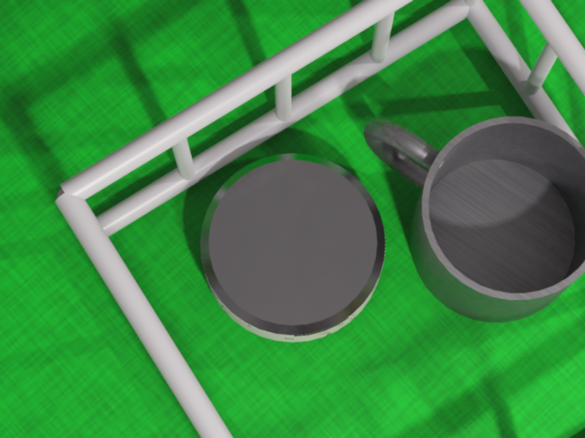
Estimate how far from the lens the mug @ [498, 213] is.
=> 31.7 inches
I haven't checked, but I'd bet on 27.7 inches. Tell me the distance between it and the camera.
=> 31.7 inches
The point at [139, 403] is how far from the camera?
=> 31.2 inches
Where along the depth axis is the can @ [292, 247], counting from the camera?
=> 30.4 inches
